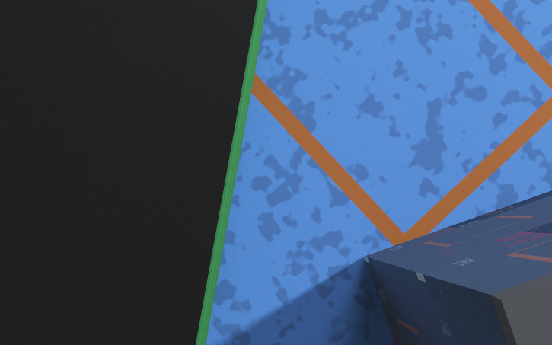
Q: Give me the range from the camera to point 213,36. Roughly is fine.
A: 15 inches.
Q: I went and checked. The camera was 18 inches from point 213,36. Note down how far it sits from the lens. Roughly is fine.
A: 18 inches.
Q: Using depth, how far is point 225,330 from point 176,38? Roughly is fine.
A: 3 inches.
